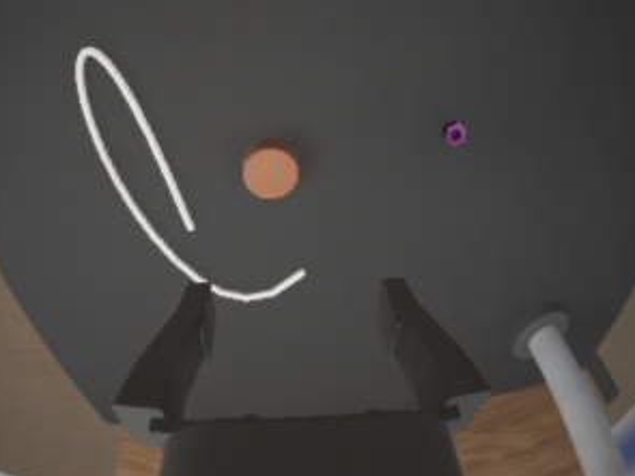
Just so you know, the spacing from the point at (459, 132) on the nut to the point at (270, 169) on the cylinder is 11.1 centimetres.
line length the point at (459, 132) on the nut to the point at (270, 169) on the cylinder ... 11.1 centimetres
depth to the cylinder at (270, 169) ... 18.7 centimetres
